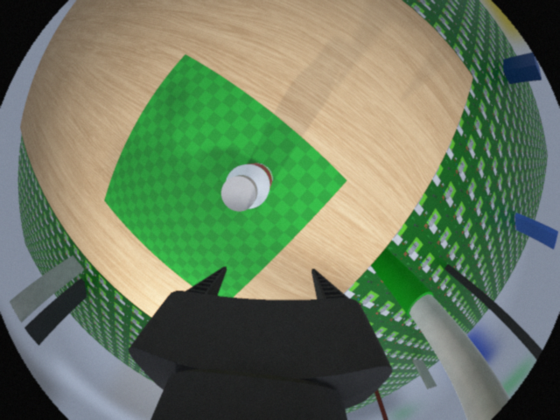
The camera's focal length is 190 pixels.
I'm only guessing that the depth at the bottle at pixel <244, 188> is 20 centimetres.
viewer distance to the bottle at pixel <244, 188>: 15 centimetres
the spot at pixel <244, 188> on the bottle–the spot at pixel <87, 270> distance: 236 centimetres
